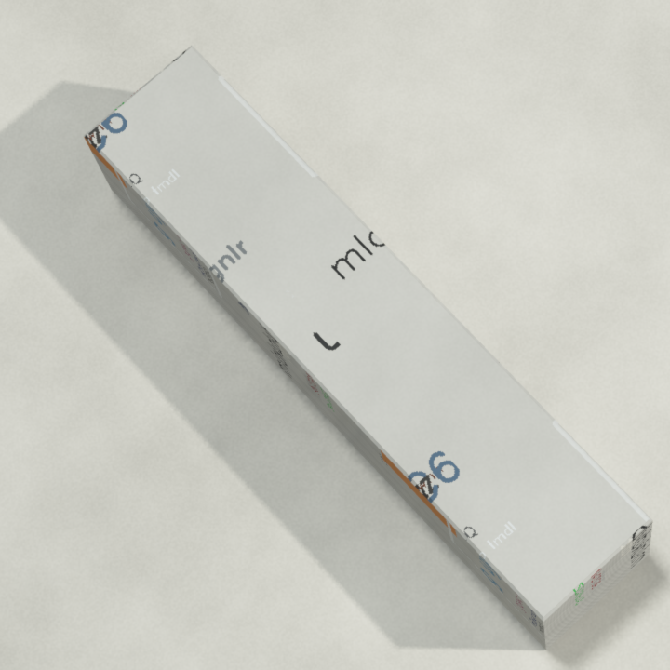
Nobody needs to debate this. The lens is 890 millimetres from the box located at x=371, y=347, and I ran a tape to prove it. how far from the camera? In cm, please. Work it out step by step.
Distance from the camera ≈ 89.0 cm (as stated)
So the depth is 89.0 cm.
